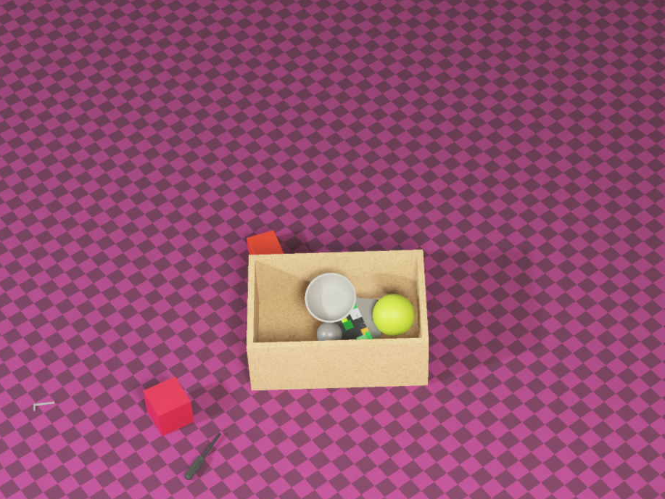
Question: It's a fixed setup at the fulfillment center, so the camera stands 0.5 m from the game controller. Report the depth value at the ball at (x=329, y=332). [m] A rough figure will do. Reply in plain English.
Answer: About 2.9 m.

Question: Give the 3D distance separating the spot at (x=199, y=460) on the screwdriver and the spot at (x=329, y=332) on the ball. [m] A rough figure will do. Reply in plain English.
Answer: approx 0.3 m

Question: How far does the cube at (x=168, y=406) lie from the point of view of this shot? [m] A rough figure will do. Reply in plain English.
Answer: I'd say 2.8 m.

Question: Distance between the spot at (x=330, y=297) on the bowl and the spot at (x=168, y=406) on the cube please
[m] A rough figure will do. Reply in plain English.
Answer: Just about 0.3 m.

